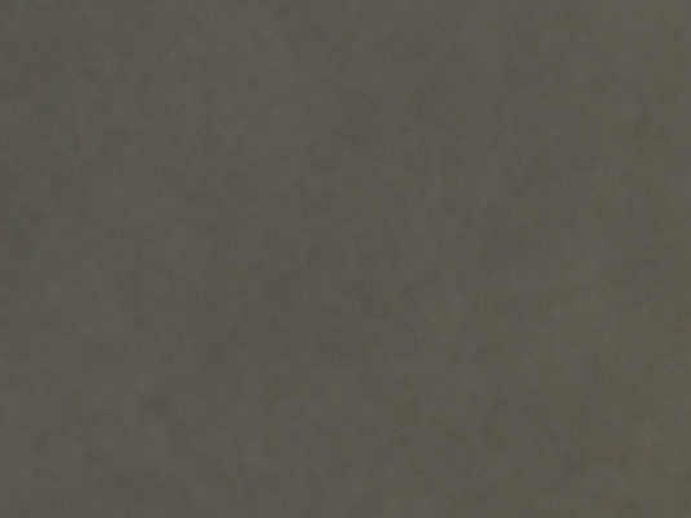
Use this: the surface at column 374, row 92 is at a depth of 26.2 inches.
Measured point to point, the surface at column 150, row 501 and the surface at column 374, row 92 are 5.8 inches apart.
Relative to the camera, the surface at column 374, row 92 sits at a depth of 26.2 inches.
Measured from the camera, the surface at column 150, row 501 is 23.5 inches away.
